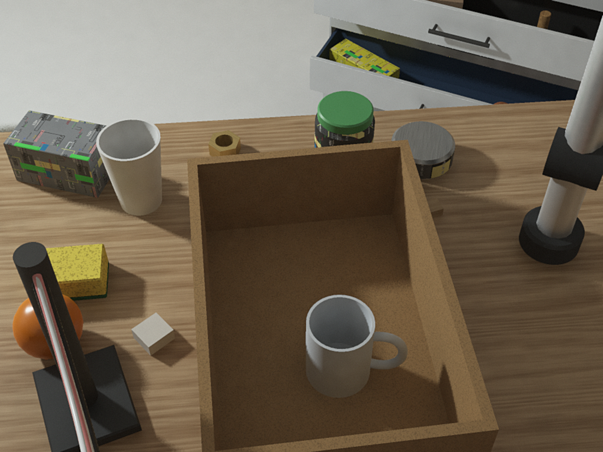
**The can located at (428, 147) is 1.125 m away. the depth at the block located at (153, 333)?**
The depth is 0.944 m.

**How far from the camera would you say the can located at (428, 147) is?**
That's 1.125 m.

